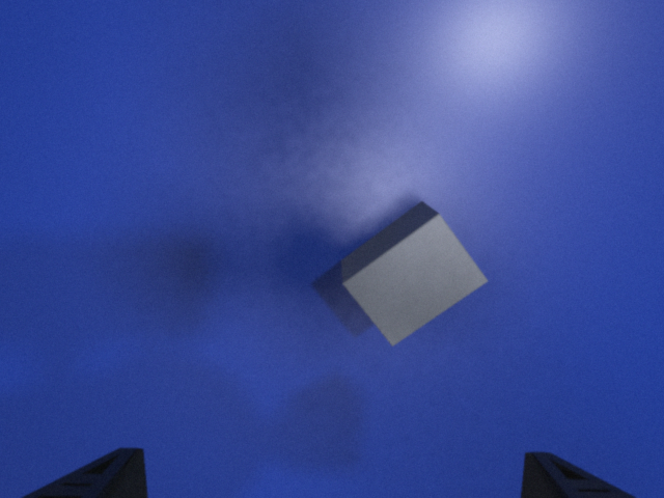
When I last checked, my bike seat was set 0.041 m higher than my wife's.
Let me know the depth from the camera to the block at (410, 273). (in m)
The camera is separated from the block at (410, 273) by 0.156 m.

